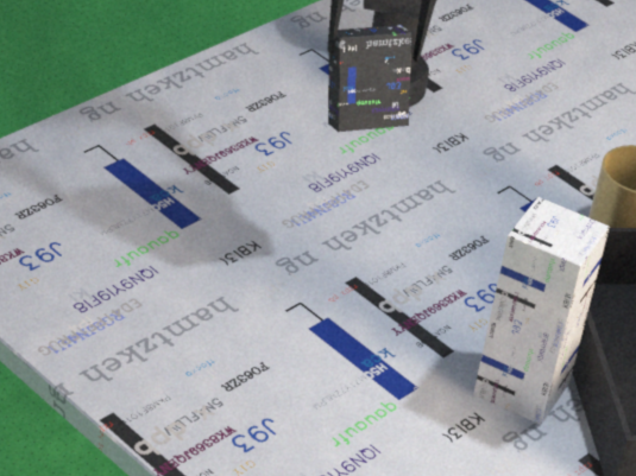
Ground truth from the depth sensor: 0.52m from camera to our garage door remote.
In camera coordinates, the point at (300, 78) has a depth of 2.32m.
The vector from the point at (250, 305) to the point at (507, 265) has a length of 0.3m.
